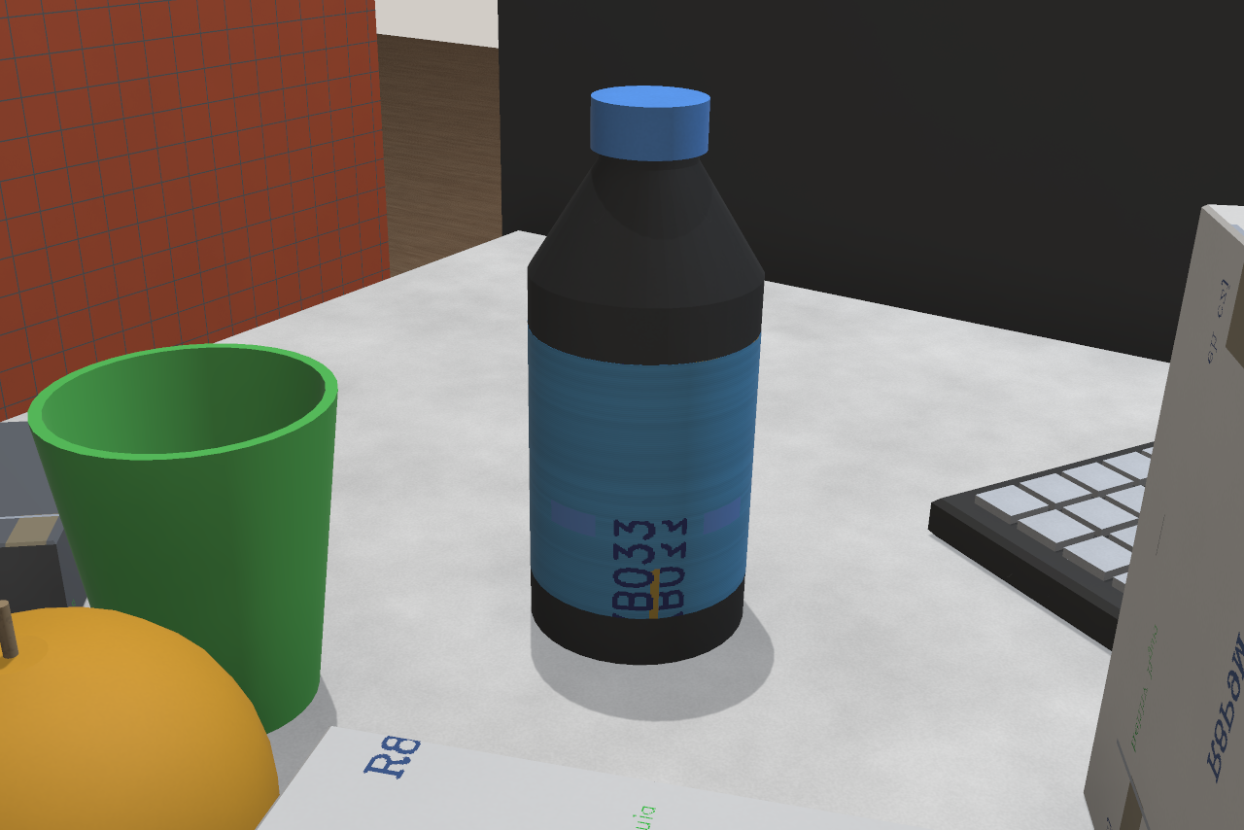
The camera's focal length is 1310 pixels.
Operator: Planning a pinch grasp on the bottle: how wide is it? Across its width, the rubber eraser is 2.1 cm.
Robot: 6.1 cm.
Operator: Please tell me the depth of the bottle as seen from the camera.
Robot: 32.6 cm.
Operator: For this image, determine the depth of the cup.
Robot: 28.9 cm.
